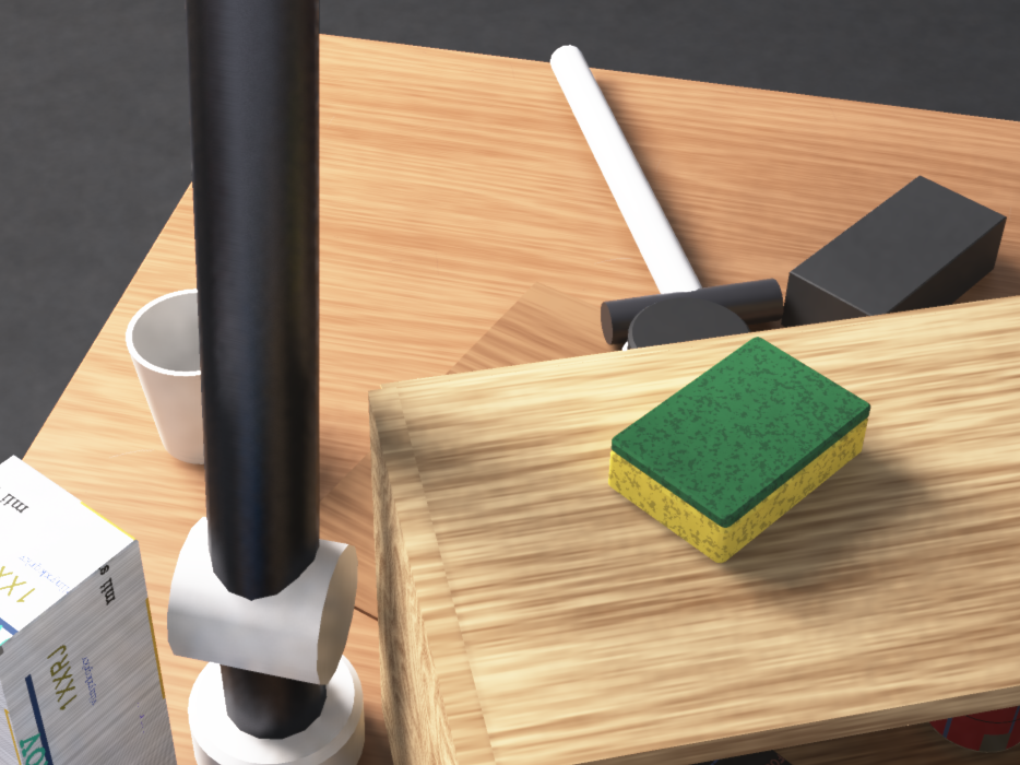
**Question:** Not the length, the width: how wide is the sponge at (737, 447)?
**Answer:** 6 cm.

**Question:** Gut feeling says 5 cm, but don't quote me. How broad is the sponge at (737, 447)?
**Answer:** 6 cm.

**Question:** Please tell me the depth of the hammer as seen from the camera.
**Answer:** 111 cm.

